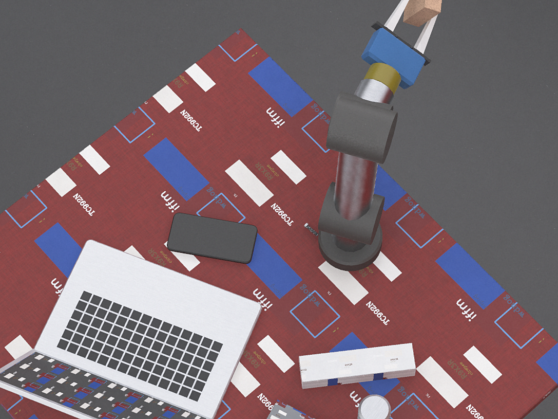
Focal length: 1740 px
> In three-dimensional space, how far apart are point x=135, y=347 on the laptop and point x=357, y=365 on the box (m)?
~0.38 m
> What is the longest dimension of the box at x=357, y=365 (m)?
~0.19 m
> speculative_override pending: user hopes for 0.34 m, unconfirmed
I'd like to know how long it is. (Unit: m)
~0.19 m
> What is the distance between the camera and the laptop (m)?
~2.99 m
